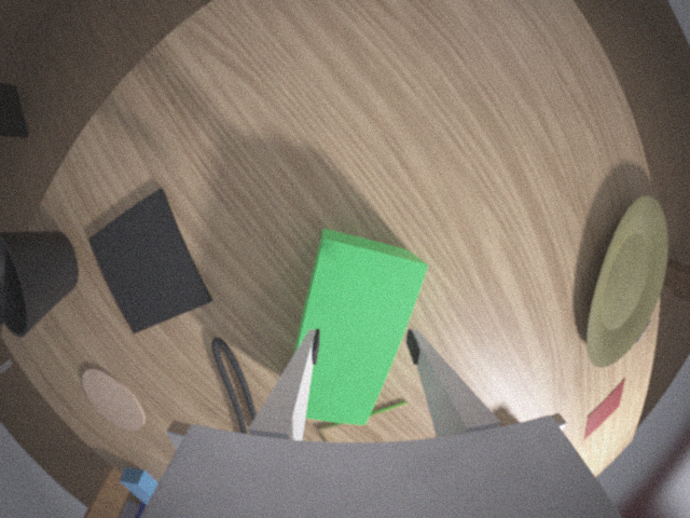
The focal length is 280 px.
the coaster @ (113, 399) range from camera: 20.6 centimetres
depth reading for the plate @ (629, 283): 22.8 centimetres
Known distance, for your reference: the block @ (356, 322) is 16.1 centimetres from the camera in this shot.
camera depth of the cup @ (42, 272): 12.3 centimetres
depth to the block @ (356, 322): 16.1 centimetres
